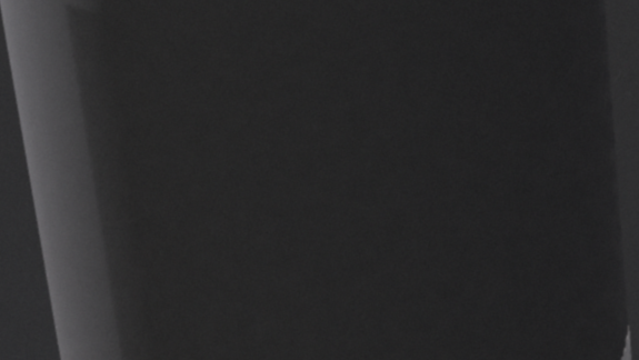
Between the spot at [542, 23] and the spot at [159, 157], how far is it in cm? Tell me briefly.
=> About 5.6 cm.
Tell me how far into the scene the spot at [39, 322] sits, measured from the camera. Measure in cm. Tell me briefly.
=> 325.8 cm.
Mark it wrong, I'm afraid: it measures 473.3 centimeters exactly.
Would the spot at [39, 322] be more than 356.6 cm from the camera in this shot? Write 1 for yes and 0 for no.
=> 1
